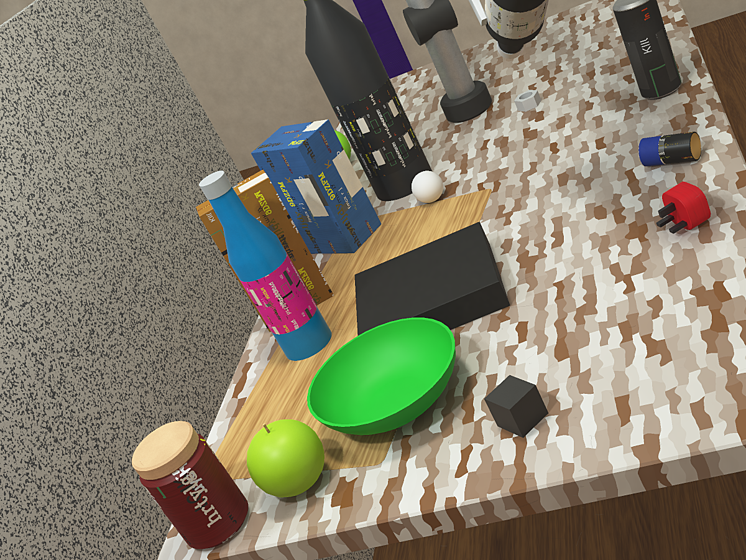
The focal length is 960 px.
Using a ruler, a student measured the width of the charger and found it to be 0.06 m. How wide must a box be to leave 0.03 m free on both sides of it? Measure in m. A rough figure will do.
0.12 m
